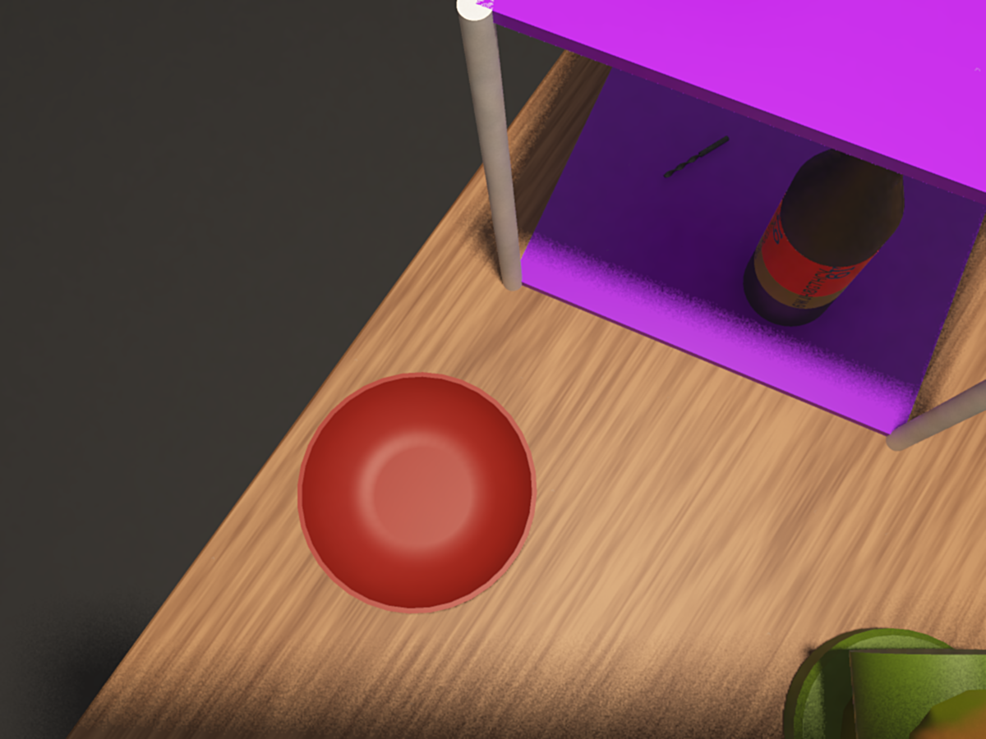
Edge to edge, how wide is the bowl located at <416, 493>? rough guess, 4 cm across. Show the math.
Depth ~ 61.7 cm
Edge pixels: (330, 578), (502, 407)
Apparent size = sqrt((502 - 330)**2 + (578 - 407)**2) = 243 px
Focal length ~ 990 px
Real size = depth * apparent size / focal length = 61.7 * 243 / 990 = 15.1 cm
